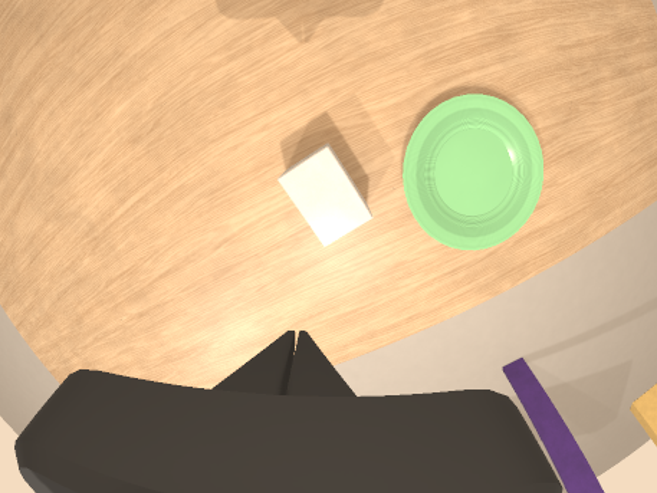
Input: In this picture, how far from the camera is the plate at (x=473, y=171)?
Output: Approximately 322 millimetres.
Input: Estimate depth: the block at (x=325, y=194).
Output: Around 282 millimetres.
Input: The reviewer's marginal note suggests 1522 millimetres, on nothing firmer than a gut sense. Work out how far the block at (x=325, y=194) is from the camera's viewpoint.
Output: 282 millimetres, roughly.
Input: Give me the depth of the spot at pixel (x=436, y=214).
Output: Looks like 334 millimetres.
